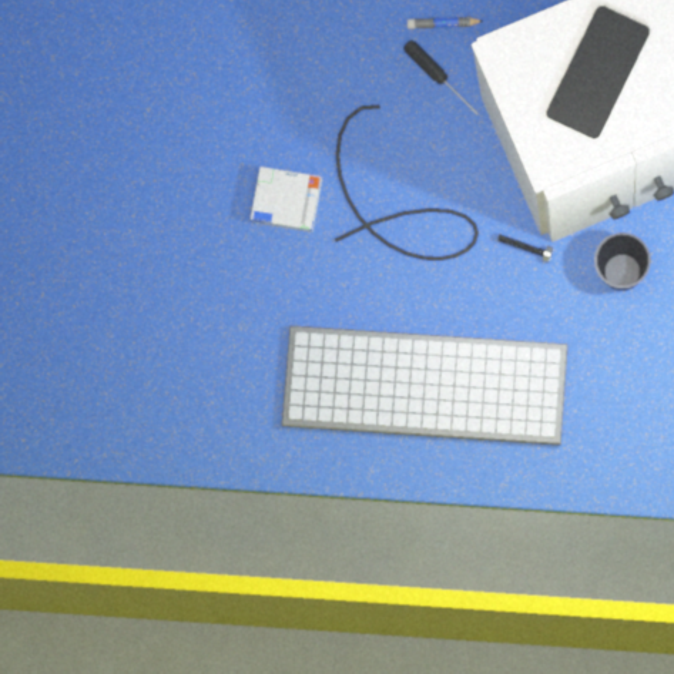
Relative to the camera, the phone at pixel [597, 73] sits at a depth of 3.76 m.
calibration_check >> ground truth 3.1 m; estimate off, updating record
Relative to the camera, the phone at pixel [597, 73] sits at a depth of 3.1 m.
